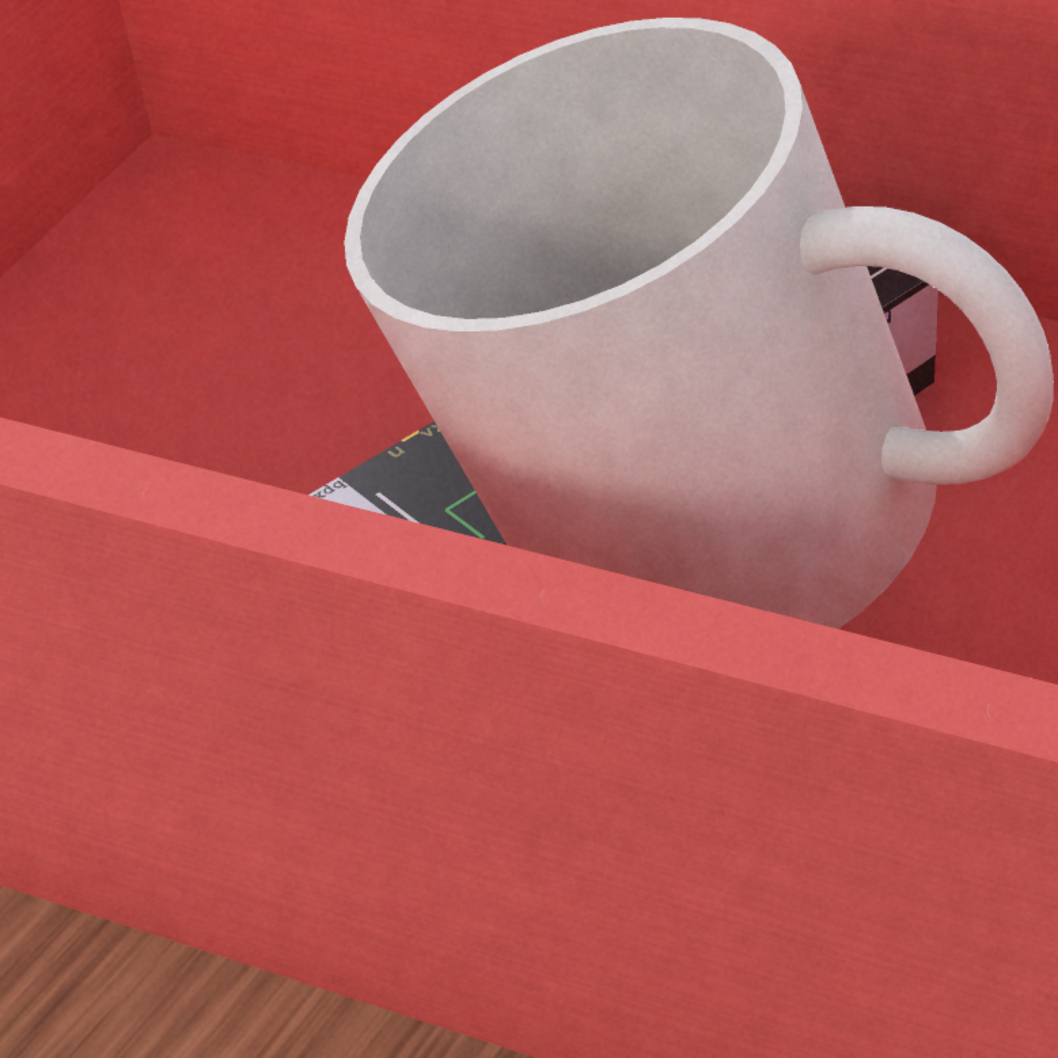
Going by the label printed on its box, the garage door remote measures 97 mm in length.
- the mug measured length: 123 mm
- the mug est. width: 87 mm
